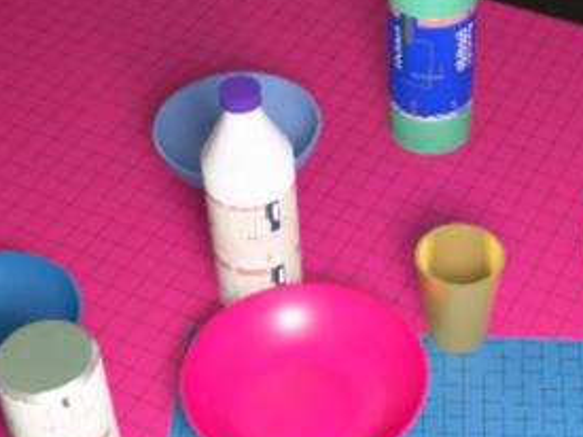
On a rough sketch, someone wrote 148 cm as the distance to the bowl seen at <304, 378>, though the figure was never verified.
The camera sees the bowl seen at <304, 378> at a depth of 105.8 cm.
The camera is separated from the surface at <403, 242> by 116.3 cm.
